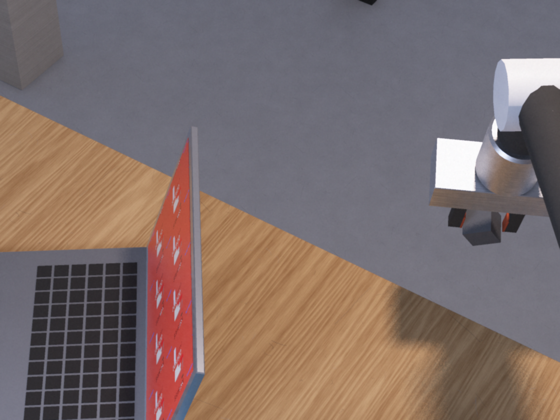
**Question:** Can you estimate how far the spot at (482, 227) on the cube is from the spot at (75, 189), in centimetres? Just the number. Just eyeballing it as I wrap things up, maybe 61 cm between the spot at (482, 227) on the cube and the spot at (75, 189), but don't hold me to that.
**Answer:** 49

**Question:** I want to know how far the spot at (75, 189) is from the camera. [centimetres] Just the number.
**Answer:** 150

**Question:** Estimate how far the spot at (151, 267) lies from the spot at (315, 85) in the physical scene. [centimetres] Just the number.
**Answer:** 171

